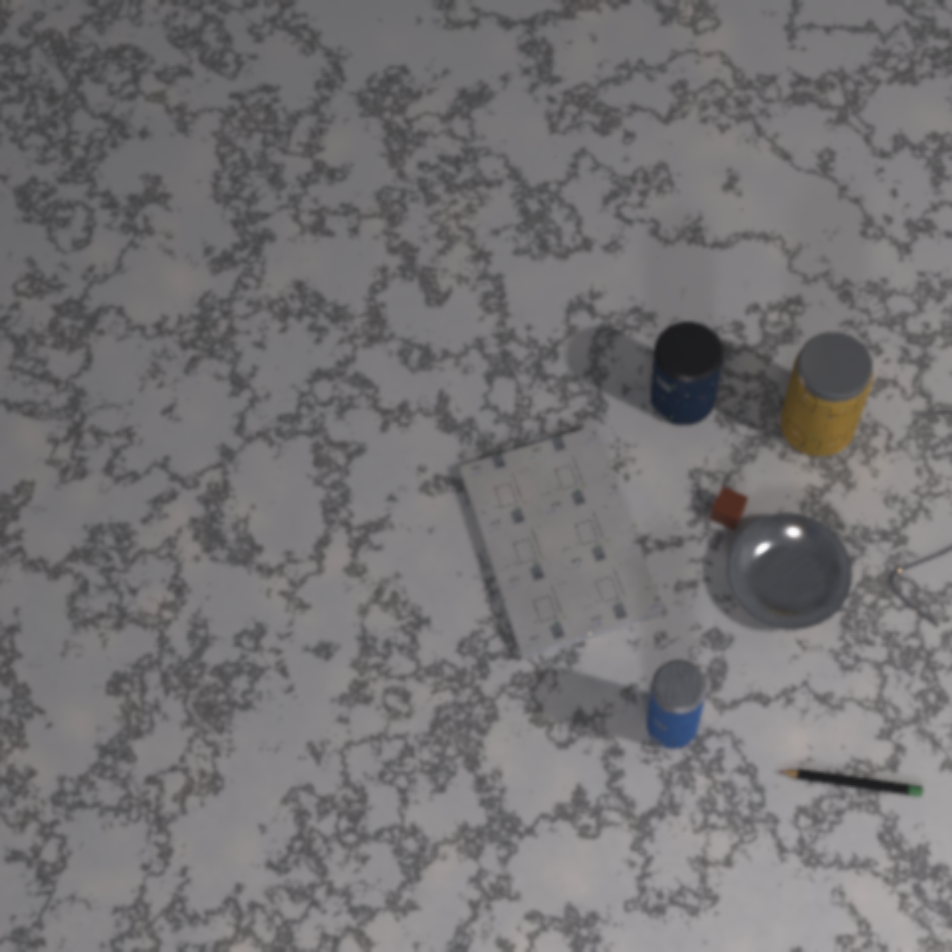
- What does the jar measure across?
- 0.3 feet
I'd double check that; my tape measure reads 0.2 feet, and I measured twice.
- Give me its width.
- 0.2 feet
